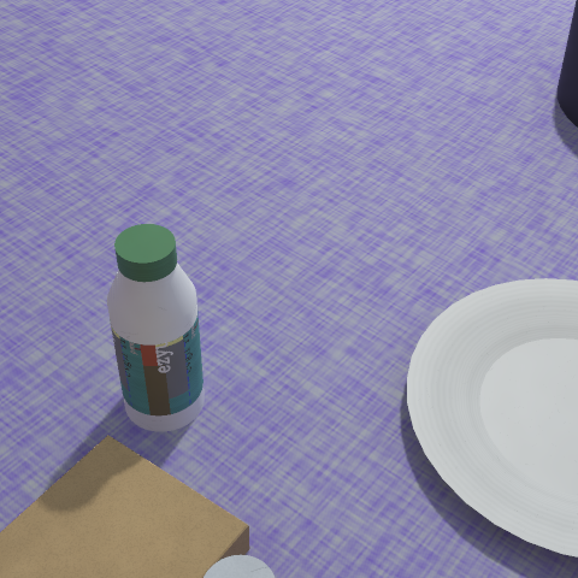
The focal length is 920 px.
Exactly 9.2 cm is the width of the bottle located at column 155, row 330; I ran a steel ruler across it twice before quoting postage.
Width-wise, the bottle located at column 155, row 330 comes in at 9.2 cm.
